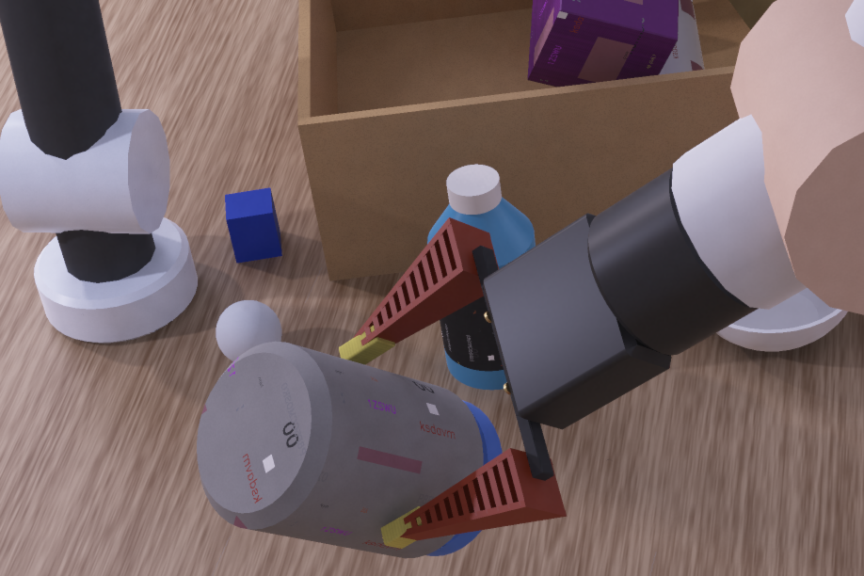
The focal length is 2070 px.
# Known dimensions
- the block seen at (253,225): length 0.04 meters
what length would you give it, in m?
0.04 meters

